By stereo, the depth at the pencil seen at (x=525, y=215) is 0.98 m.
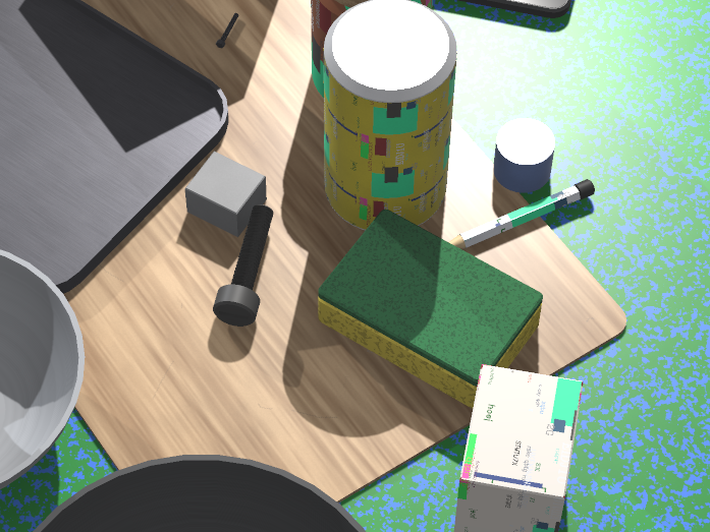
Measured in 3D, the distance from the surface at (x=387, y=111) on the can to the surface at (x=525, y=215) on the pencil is 0.109 m.
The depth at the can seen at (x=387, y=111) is 0.902 m.
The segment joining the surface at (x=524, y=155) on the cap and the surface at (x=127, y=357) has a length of 0.202 m.
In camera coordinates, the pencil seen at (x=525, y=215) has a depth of 0.98 m.
